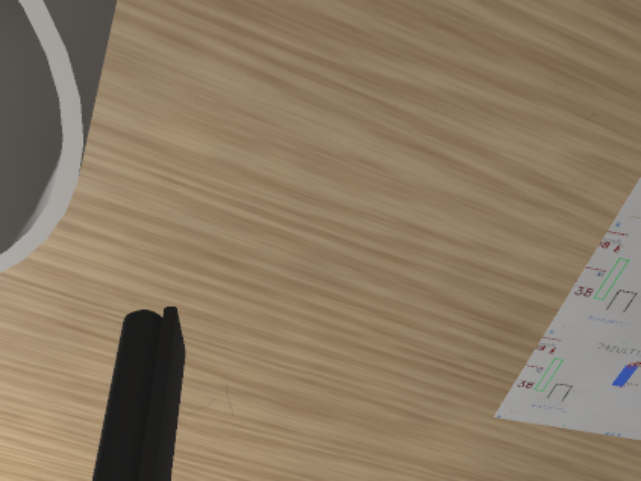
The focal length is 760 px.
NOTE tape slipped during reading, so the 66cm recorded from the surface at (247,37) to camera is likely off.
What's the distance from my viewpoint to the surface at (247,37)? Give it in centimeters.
21
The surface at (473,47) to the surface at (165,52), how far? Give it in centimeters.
8.6
